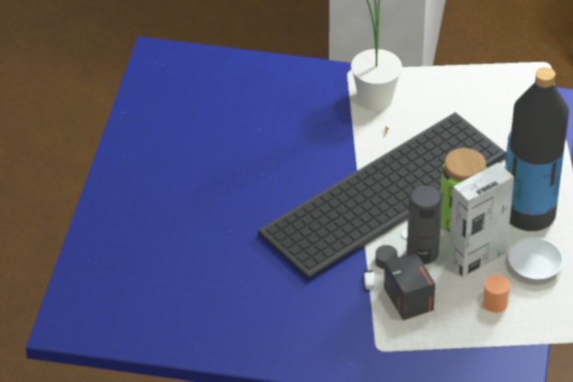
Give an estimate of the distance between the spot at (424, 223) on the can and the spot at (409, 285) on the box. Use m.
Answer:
0.11 meters
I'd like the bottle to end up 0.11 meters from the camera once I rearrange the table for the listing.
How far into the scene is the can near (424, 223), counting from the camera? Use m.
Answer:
That's 3.16 meters.
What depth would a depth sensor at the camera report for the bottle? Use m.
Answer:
Depth: 3.17 meters.
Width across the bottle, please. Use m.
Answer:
I'd estimate 0.09 meters.
